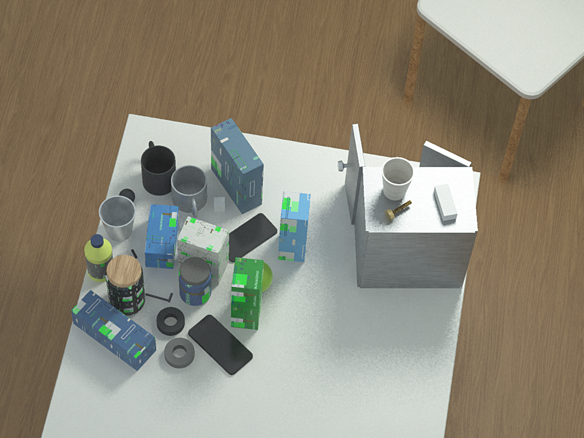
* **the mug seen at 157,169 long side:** 0.4 ft
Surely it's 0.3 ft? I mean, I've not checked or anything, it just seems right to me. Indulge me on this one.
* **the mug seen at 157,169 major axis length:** 0.4 ft
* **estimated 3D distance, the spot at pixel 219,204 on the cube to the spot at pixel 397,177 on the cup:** 1.6 ft
